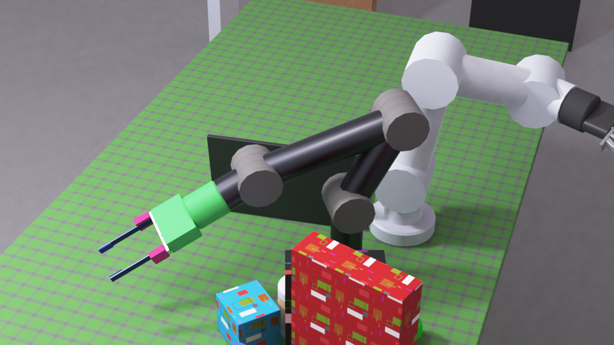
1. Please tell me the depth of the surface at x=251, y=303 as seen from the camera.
around 1.7m
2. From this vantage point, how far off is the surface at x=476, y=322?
around 1.8m
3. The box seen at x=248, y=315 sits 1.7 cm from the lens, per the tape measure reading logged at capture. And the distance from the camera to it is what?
That 1.7 cm doesn't fit this picture. I'd estimate 1.7m.
